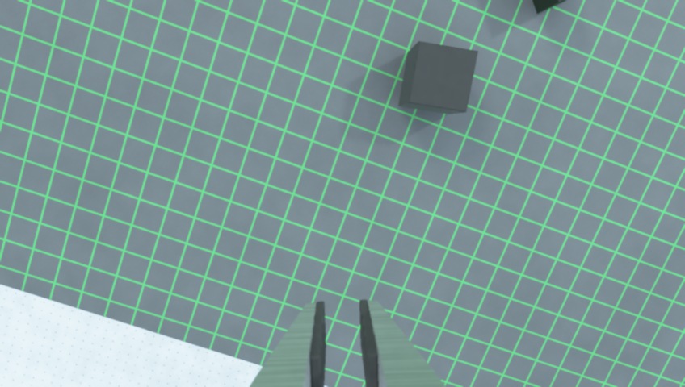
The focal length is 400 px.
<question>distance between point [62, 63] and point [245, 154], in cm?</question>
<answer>approximately 10.5 cm</answer>
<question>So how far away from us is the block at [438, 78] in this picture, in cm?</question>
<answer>approximately 19 cm</answer>
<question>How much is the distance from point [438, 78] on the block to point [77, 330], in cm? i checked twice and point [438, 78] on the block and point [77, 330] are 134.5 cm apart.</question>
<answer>134.5 cm</answer>
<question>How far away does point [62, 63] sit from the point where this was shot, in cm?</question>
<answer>approximately 21 cm</answer>
